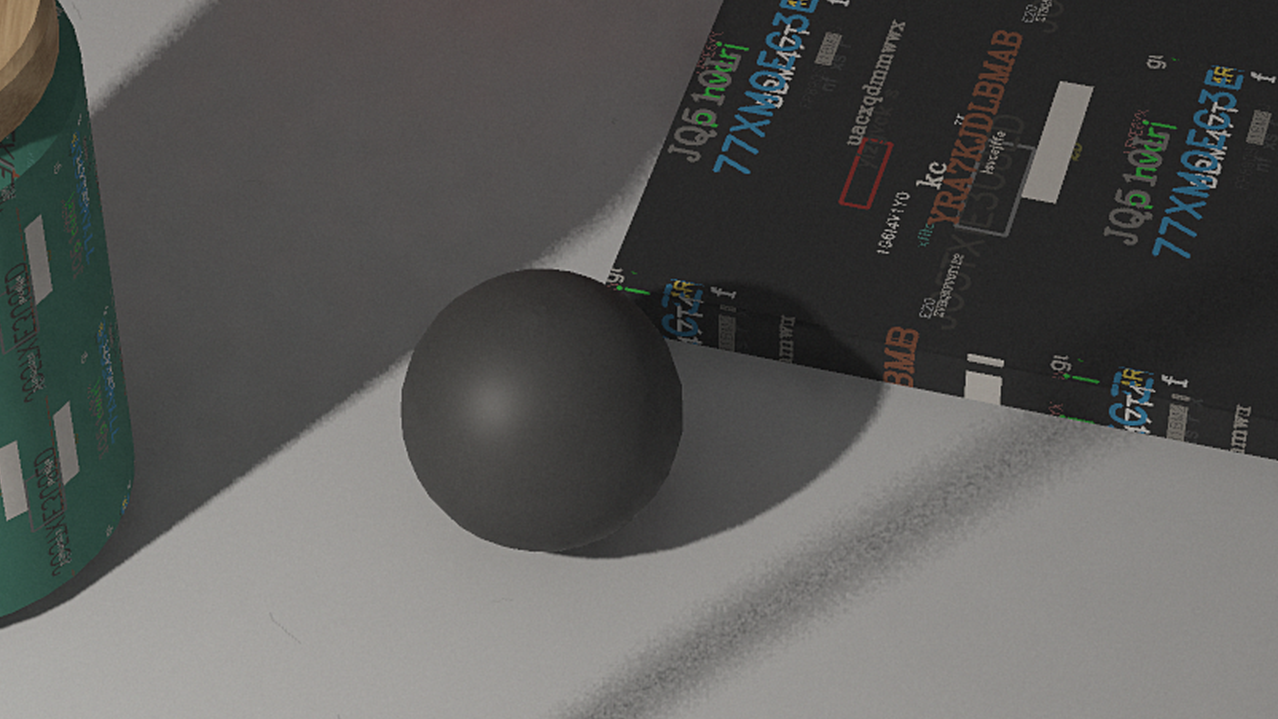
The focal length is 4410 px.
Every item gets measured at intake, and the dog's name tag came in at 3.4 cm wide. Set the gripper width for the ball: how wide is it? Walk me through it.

Distance ≈ 87.0 cm
Edge pixels: (402, 409), (681, 409)
Size in the image = 681 - 402 = 279 px
Physical size = distance * size in the image / focal length = 87.0 * 279 / 4410 = 5.5 cm
